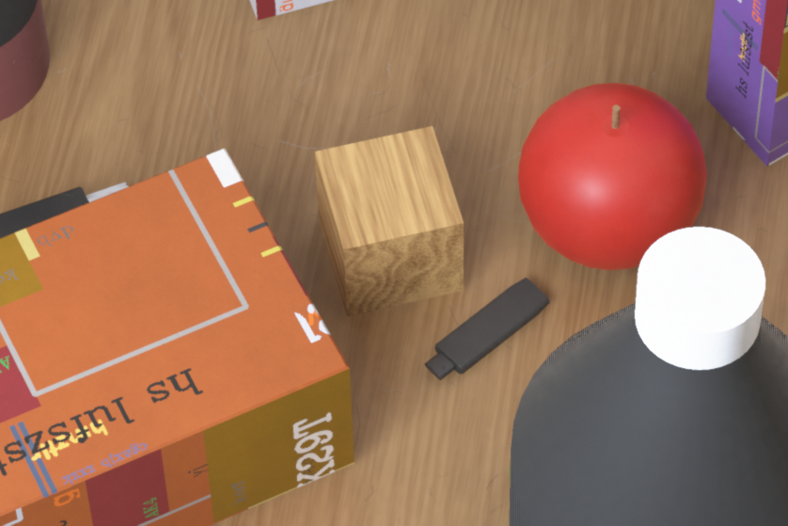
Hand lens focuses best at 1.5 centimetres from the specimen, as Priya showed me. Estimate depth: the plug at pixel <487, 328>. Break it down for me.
Real size ≈ 4.8 cm
Endpoints: (431, 372), (538, 289)
Apparent size = sqrt((538 - 431)^2 + (372 - 289)^2) = 135 px
Focal length ≈ 3500 px
Distance from the camera = focal length * real size / apparent size = 3500 * 4.8 / 135 = 124.4 cm
